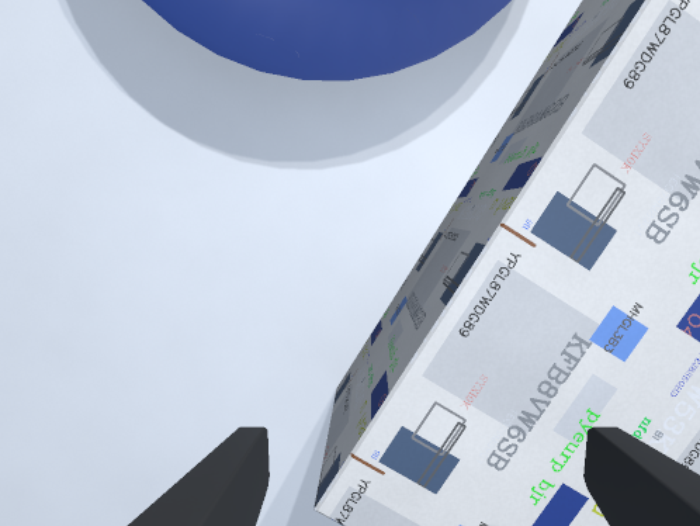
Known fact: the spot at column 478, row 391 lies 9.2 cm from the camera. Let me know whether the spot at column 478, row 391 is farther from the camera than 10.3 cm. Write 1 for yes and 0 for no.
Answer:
0
